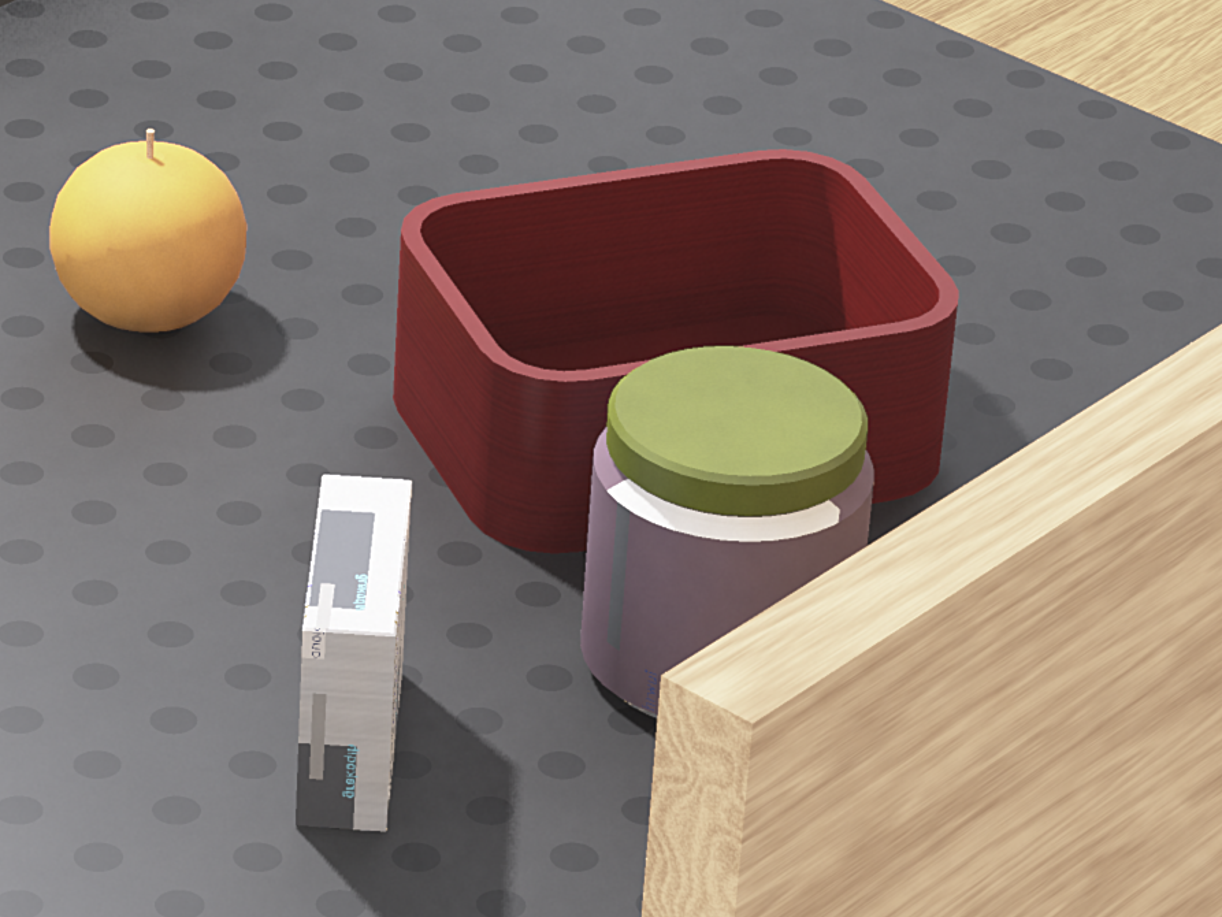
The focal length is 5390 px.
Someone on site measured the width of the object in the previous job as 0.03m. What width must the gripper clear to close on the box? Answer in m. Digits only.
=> 0.03
